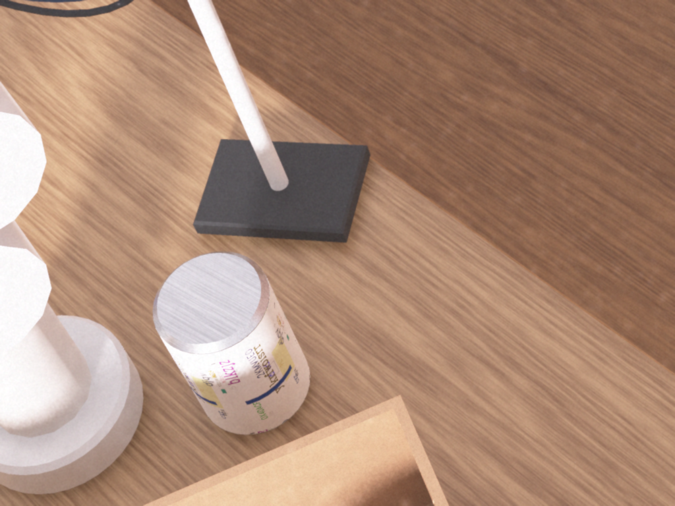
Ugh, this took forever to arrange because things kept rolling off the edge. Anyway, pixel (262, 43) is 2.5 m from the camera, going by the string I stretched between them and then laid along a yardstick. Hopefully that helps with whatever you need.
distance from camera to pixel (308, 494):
1.09 m
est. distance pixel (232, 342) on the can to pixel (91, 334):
0.17 m
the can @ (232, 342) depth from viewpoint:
1.12 m
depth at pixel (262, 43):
2.5 m
